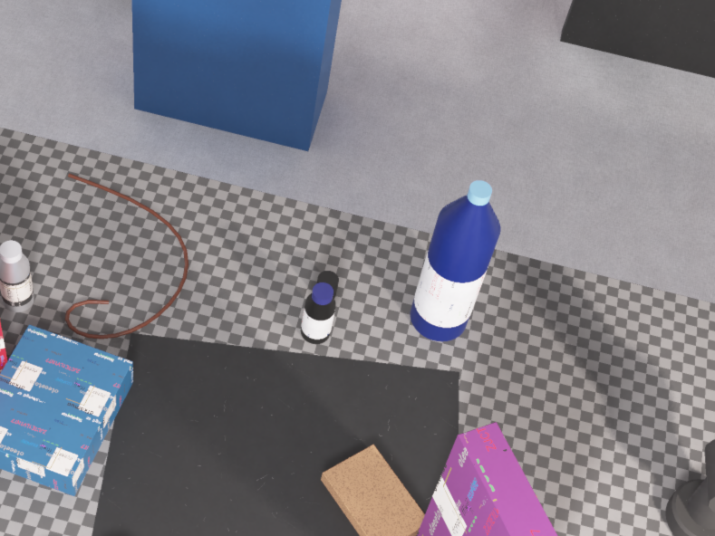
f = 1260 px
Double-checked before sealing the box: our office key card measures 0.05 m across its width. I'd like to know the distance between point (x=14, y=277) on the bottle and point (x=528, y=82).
1.99 m
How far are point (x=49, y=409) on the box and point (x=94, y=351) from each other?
0.11 m
